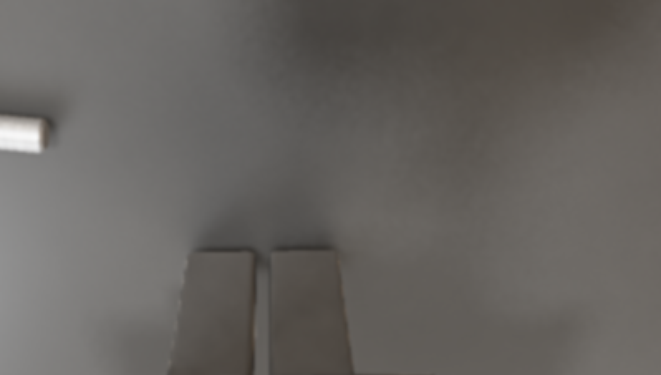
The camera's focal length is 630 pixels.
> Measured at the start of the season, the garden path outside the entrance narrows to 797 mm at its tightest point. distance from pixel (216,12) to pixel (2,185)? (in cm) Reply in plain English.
In the real scene, pixel (216,12) and pixel (2,185) are separated by 4.7 cm, point to point.
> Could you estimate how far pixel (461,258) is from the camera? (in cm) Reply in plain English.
The distance from the camera to pixel (461,258) is 12.1 cm.
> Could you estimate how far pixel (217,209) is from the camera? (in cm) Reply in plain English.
Pixel (217,209) has a depth from the camera of 10.9 cm.
